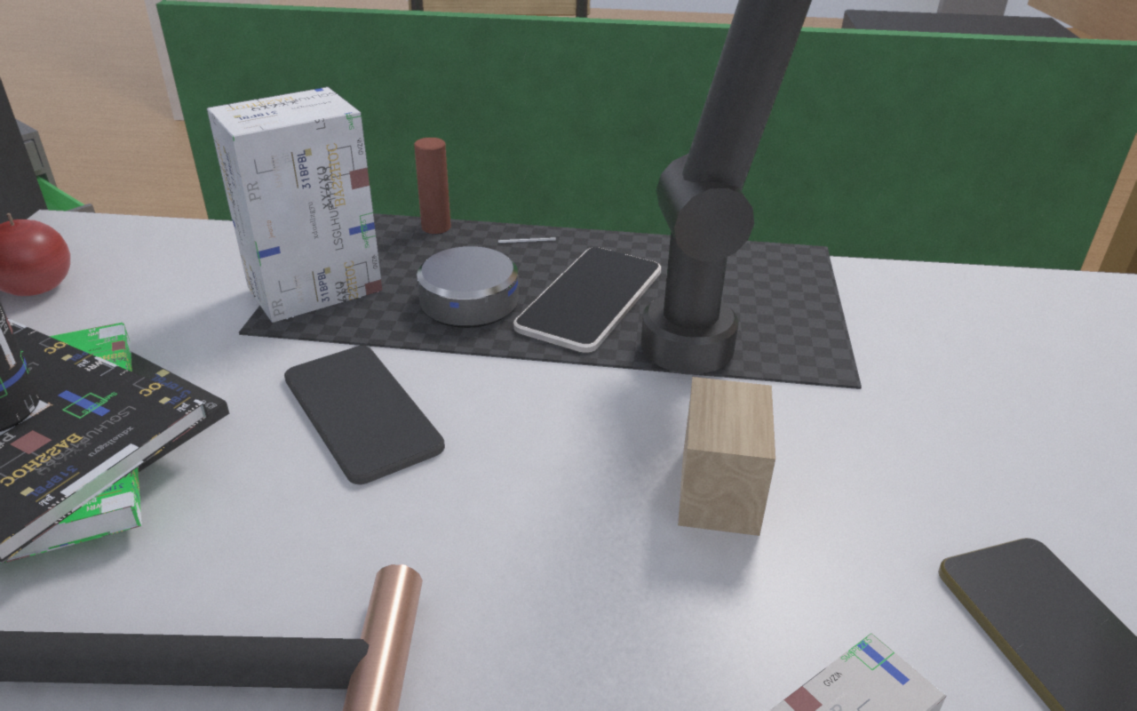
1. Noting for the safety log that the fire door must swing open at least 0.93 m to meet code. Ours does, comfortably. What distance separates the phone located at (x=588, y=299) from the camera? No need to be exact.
0.75 m.
